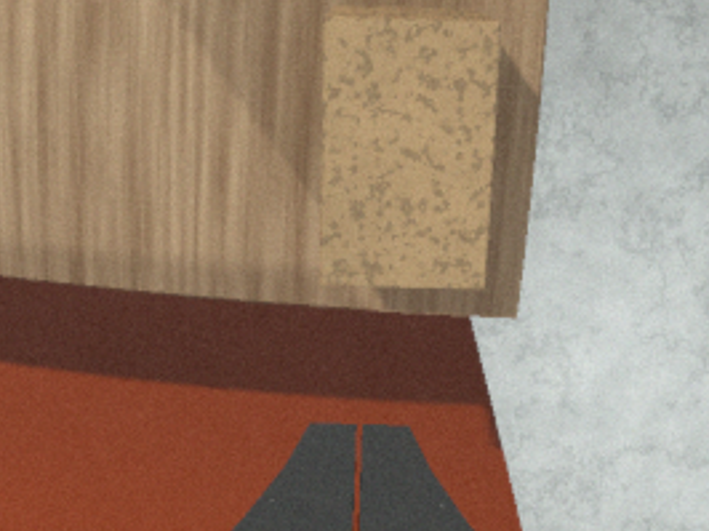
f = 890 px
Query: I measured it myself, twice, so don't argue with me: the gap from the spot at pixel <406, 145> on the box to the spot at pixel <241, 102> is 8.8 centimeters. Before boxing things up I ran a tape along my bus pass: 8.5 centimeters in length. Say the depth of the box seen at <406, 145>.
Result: 24.8 centimeters
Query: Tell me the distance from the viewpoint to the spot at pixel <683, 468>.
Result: 114.8 centimeters
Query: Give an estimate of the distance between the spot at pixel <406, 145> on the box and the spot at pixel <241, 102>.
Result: 8.8 centimeters
